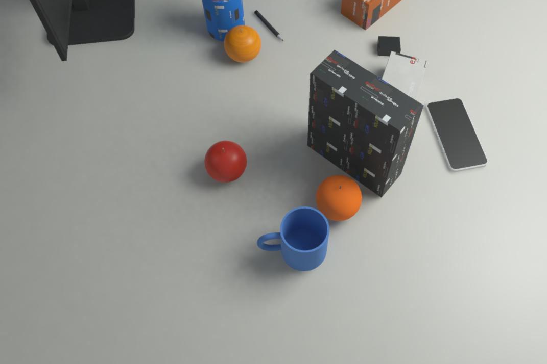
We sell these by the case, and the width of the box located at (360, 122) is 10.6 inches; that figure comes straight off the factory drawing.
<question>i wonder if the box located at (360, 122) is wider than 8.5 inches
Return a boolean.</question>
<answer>True</answer>
